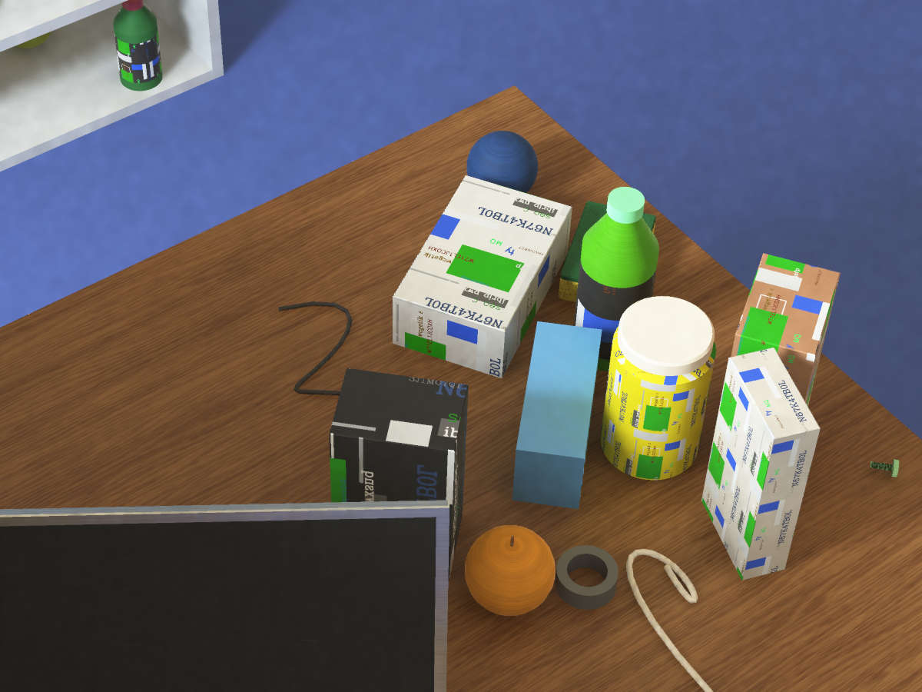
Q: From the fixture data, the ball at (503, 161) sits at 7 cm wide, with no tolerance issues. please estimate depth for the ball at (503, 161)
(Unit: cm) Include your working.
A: Real span = 7.0 cm (as stated)
Edge pixels: (471, 148), (537, 168)
Span in the image = √((537 − 471)² + (168 − 148)²) = 69 px
Focal length ≈ 1980 px
Depth = focal length × real span / span in the image = 1980 × 7.0 / 69 = 200.9 cm
